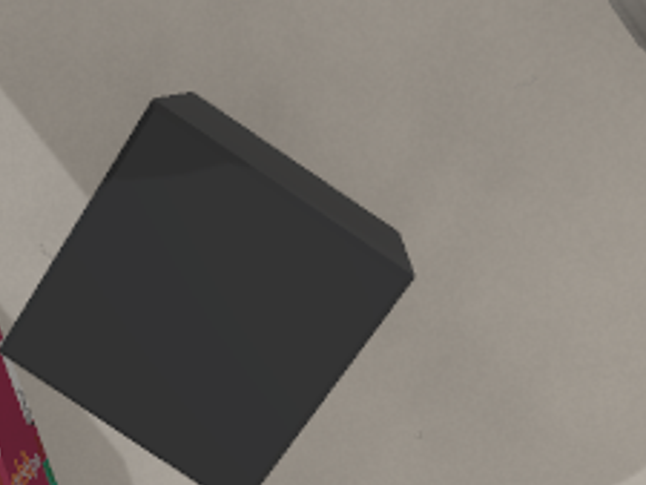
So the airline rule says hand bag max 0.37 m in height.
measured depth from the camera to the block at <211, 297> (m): 0.135
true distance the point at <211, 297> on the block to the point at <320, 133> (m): 0.045
